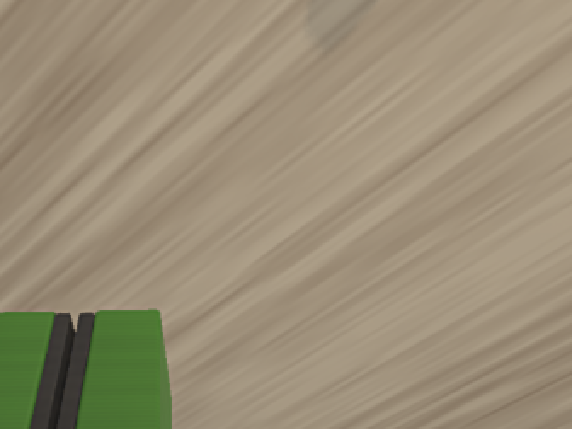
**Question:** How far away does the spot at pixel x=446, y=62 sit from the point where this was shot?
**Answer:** 21.6 cm.

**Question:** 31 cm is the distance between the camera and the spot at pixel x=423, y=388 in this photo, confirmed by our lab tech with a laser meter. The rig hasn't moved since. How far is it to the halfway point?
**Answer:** 15.5 cm.

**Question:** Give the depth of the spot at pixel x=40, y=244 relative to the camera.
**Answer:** 26 cm.

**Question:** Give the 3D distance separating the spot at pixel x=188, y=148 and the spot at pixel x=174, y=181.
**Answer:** 1.3 cm.

